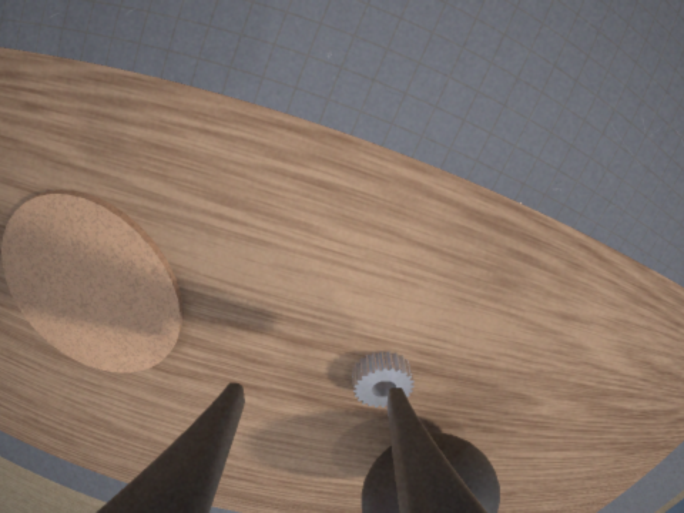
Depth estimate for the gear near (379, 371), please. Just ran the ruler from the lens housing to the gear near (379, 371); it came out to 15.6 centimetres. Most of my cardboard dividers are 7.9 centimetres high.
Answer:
It's 15.6 centimetres away.
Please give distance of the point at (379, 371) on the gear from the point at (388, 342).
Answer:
I get 1.3 centimetres.
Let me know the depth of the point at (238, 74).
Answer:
Depth: 10.7 centimetres.
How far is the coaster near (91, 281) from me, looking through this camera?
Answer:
It's 13.7 centimetres away.
